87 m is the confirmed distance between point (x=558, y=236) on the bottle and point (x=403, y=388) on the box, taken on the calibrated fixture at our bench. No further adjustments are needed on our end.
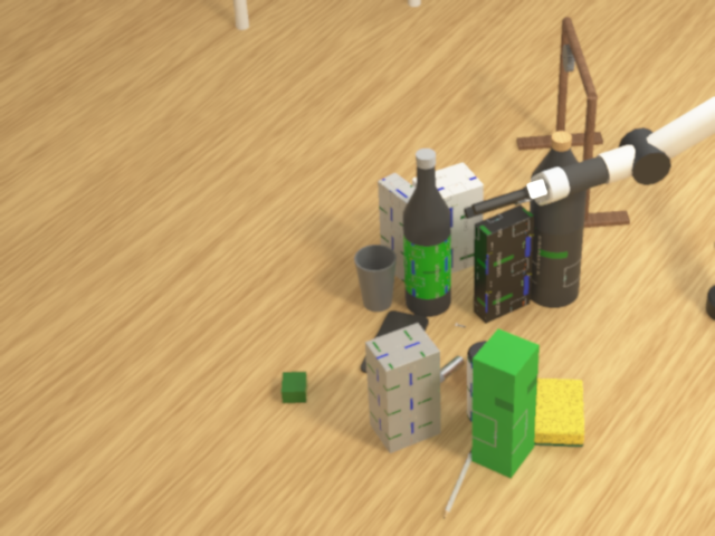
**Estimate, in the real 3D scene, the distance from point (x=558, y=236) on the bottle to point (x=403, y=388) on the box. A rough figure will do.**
87 m can't be right. It looks like about 0.4 m.

